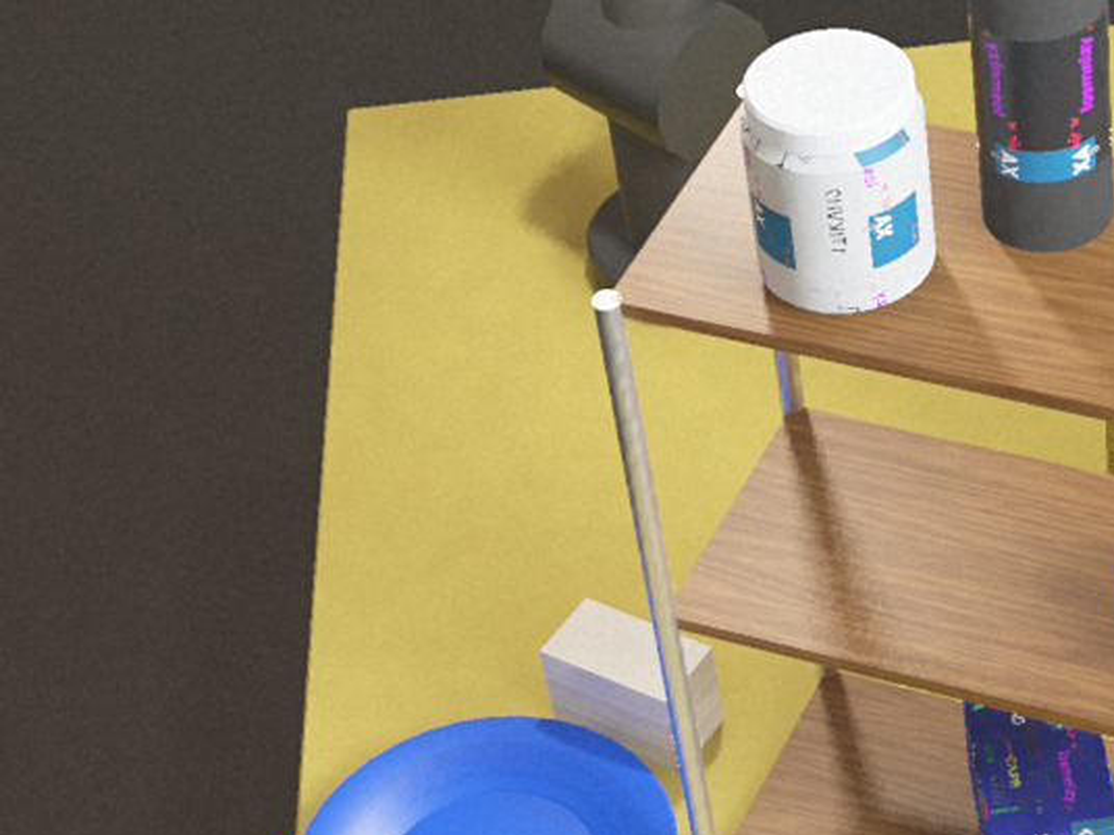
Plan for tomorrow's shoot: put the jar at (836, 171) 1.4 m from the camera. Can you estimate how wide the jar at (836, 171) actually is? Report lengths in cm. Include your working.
Depth ≈ 136.9 cm
Edges: (746, 179), (928, 164)
Size in the image = √((928 - 746)² + (179 - 164)²) = 183 px
Focal length ≈ 3190 px
Real size = depth · size in the image / focal length = 136.9 · 183 / 3190 = 7.9 cm
